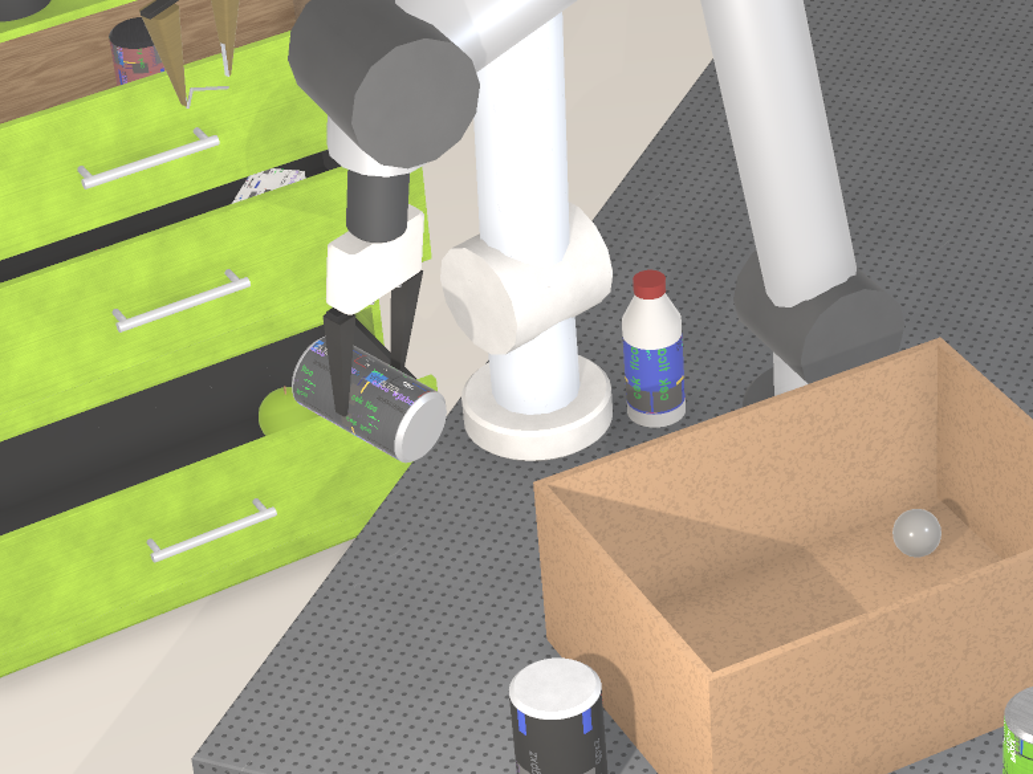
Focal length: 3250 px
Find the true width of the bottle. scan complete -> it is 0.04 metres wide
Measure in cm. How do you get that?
Real span ≈ 4.0 cm (given)
So the width is 4.0 cm.
